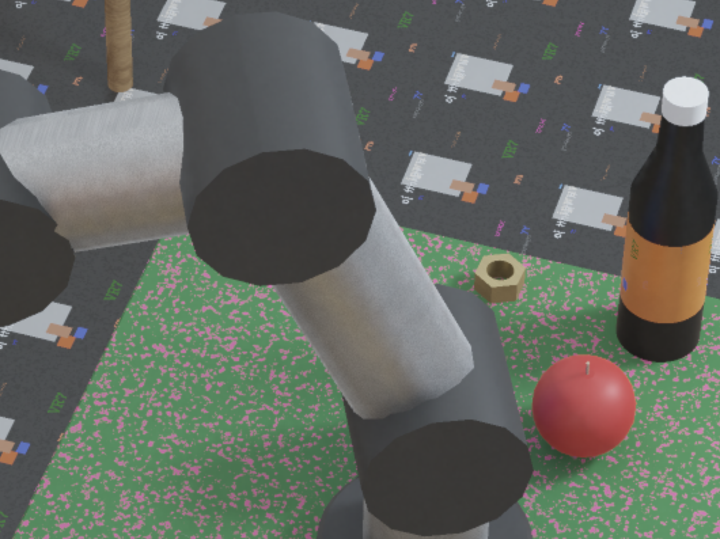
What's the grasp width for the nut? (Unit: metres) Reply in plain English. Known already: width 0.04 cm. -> That 0.04 cm doesn't fit this picture. I'd estimate 0.04 m.
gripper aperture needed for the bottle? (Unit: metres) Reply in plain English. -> Somewhere near 0.06 m.
